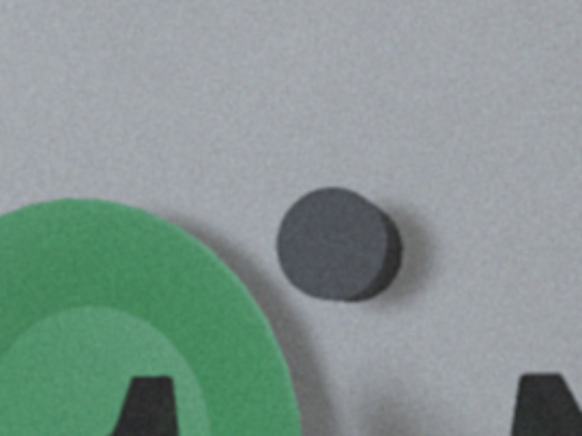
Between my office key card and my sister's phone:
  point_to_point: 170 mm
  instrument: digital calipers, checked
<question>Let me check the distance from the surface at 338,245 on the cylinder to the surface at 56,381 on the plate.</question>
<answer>Around 122 mm.</answer>
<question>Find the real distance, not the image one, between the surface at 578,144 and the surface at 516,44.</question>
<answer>Approximately 37 mm.</answer>
